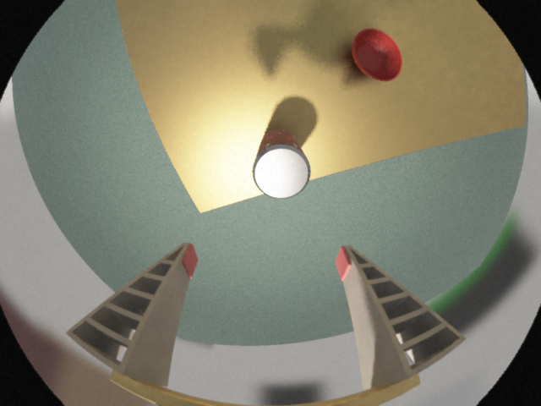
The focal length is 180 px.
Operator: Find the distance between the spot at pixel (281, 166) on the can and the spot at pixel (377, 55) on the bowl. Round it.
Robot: About 27 cm.
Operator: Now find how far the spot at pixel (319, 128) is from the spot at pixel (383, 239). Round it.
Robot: About 166 cm.
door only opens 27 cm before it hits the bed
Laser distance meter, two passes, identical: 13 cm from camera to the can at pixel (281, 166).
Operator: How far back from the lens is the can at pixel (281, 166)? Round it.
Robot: 13 cm.
